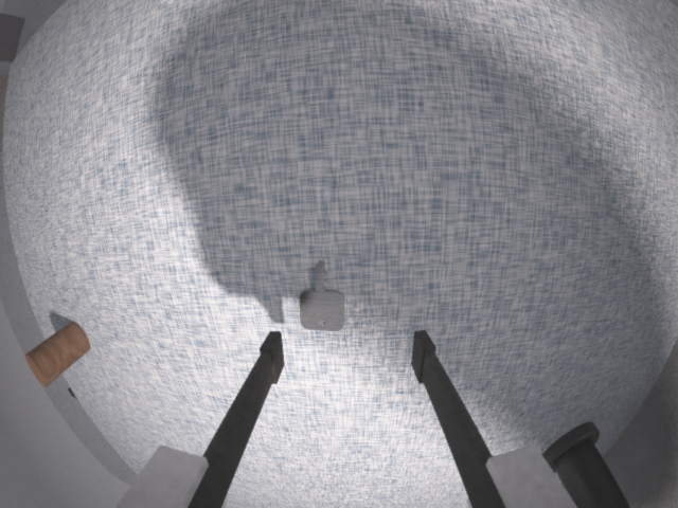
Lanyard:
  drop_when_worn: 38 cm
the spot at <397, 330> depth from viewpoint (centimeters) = 17
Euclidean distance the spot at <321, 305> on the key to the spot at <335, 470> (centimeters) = 21
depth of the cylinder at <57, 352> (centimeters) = 16
